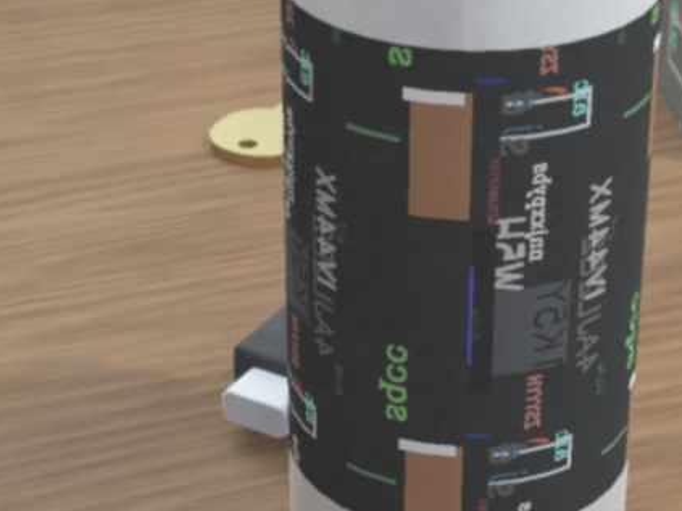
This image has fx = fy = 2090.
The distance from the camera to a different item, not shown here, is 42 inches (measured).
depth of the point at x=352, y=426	11 inches
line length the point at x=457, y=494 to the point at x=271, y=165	6 inches
